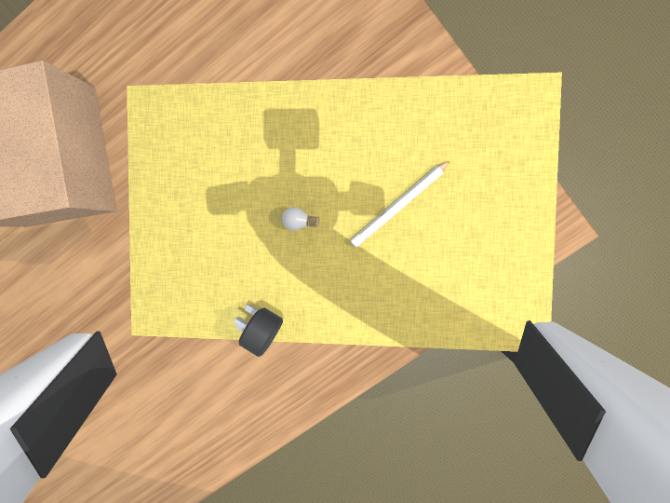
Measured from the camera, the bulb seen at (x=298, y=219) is 36.3 cm away.
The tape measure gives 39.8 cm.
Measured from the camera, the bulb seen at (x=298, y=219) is 39.8 cm away.
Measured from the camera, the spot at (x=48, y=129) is 37.2 cm away.
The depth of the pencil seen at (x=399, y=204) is 40 cm.
